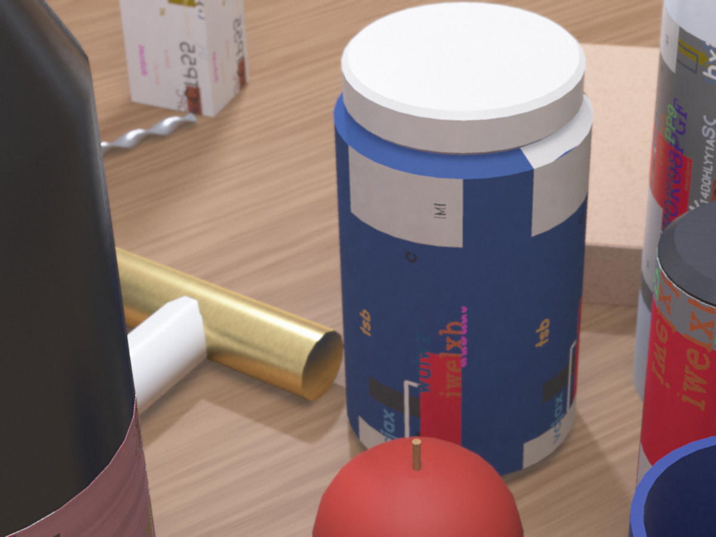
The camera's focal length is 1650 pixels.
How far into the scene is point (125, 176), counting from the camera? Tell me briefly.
Estimated at 0.728 meters.

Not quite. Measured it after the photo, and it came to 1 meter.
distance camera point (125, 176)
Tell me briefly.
That's given as 1 meter.

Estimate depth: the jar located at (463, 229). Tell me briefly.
The depth is 0.677 meters.

